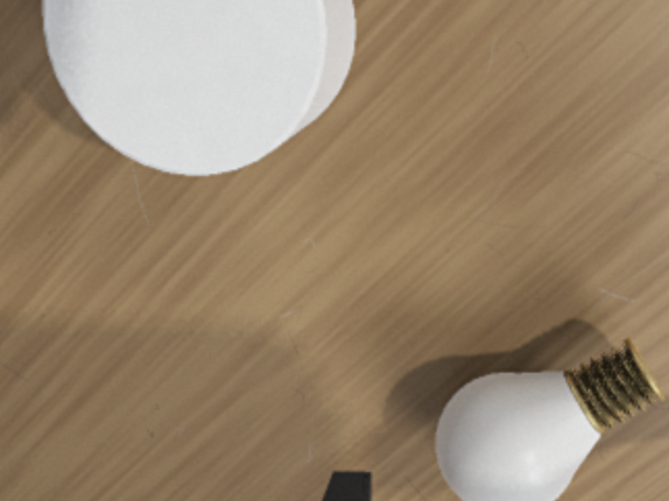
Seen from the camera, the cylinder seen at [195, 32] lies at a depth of 12.6 centimetres.
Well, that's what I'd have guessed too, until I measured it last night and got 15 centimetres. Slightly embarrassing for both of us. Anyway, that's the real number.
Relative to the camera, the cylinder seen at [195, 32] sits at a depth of 15 centimetres.
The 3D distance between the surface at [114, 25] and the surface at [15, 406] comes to 12 centimetres.
